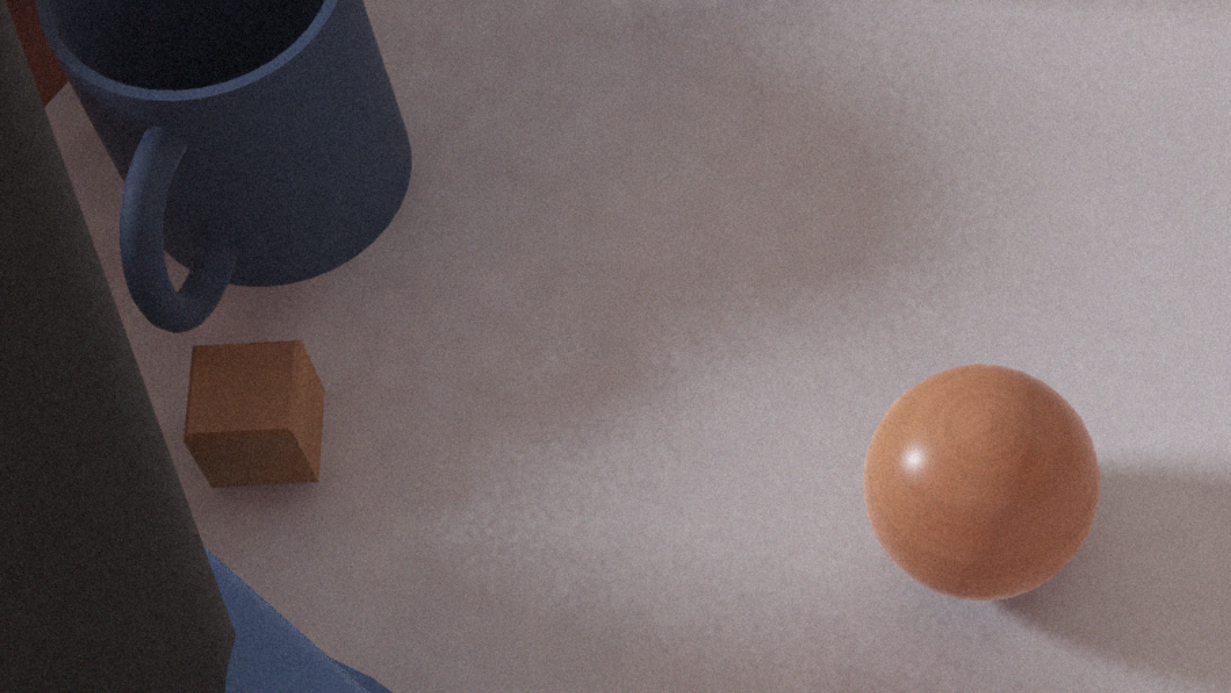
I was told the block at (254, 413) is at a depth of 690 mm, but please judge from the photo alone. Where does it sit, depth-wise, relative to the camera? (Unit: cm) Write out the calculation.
Real size ≈ 3.4 cm
Edge pixels: (186, 417), (322, 410)
Size in the image = √((322 - 186)² + (417 - 410)²) = 136 px
Focal length ≈ 2200 px
Distance from the camera = focal length × real size / size in the image = 2200 × 3.4 / 136 = 55.0 cm
